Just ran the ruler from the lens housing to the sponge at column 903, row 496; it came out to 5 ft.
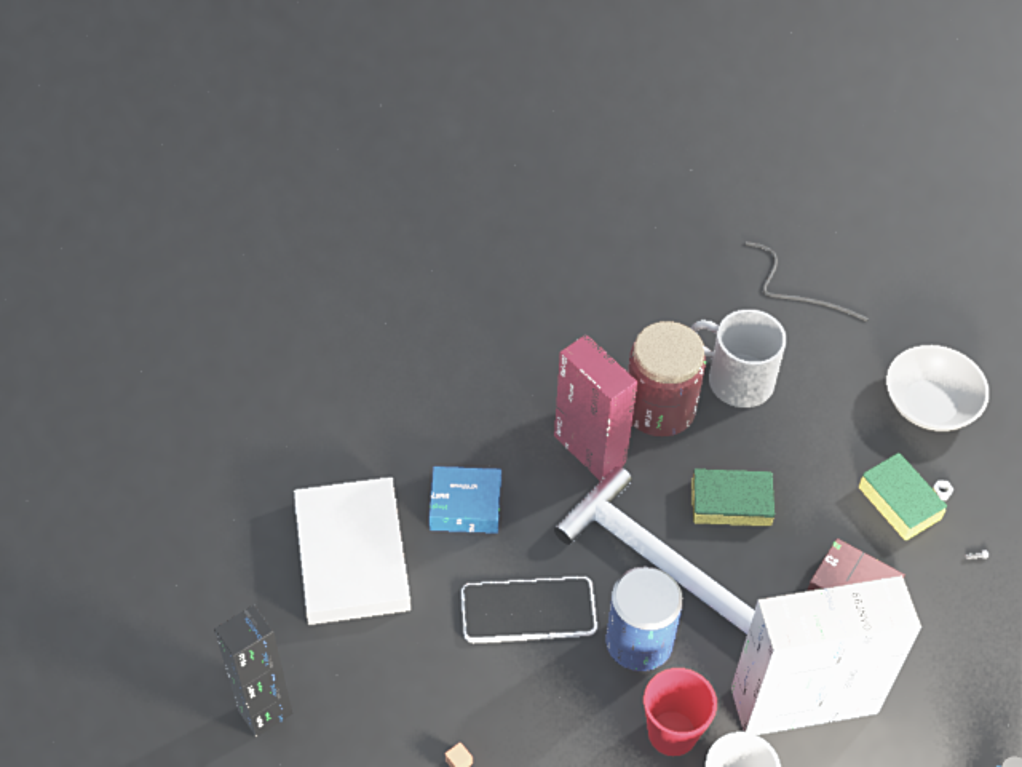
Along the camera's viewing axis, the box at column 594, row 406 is 4.8 ft out.
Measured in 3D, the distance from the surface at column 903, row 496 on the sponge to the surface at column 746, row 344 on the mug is 0.7 ft.
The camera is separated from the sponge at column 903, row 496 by 5 ft.
